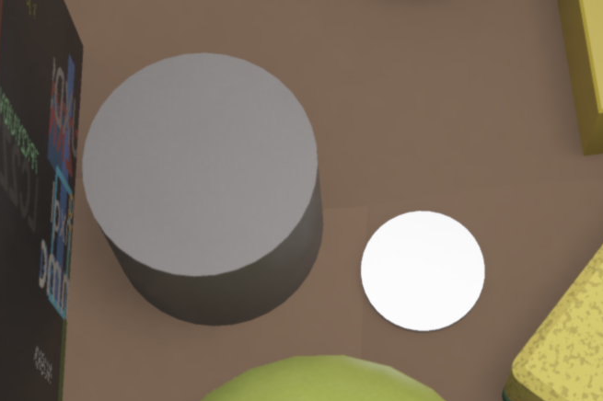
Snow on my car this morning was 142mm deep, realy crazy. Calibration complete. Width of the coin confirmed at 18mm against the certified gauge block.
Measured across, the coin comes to 18mm.
